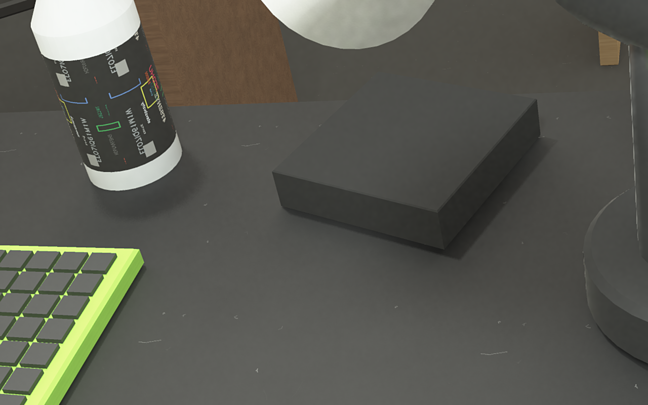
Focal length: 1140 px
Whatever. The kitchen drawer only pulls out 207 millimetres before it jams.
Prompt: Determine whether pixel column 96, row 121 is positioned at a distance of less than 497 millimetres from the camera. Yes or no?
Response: No.

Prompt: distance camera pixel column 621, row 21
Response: Roughly 463 millimetres.

